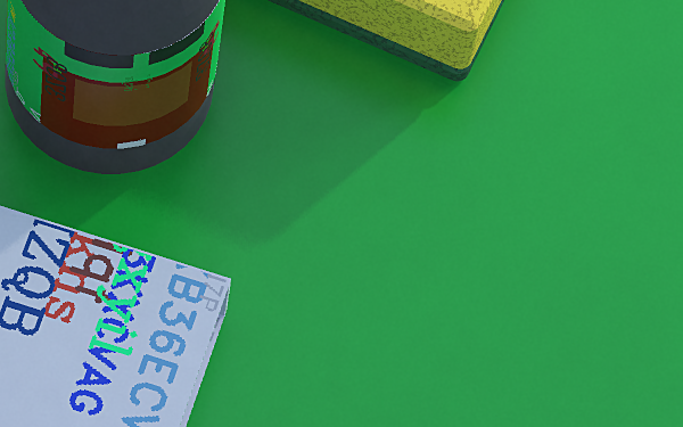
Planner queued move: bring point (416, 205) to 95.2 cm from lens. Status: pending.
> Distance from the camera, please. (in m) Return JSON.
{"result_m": 1.143}
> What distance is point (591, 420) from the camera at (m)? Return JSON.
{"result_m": 1.123}
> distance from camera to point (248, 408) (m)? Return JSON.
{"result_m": 1.117}
